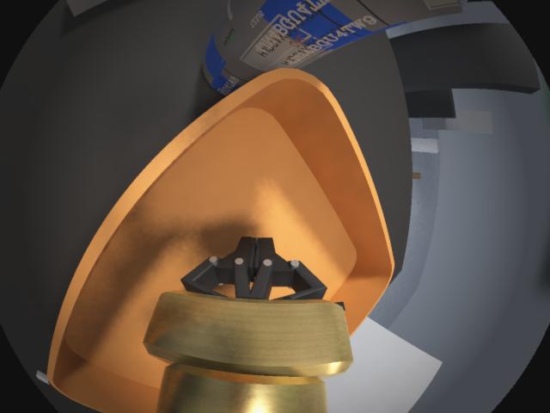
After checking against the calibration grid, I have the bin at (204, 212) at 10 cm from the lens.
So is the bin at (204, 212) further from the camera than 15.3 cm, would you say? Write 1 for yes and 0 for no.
0
